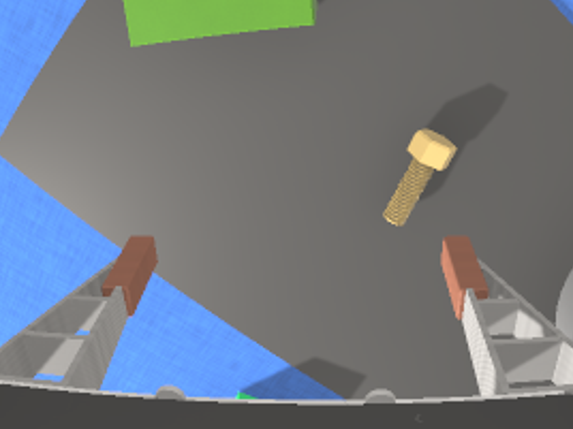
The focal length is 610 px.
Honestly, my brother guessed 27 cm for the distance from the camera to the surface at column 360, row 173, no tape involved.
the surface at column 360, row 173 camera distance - 25 cm.
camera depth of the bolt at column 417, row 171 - 23 cm.
